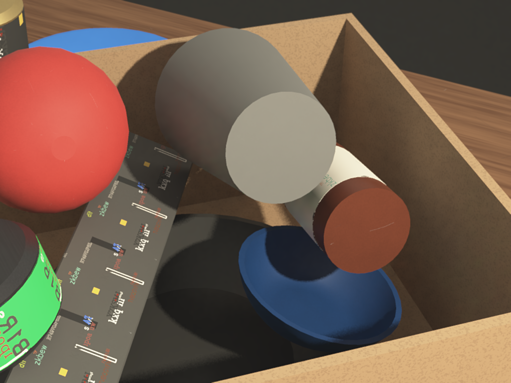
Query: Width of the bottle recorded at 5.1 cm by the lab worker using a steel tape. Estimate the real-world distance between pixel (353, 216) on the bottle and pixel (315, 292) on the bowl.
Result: Approx. 6.5 cm.
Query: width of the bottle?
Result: 5.1 cm.
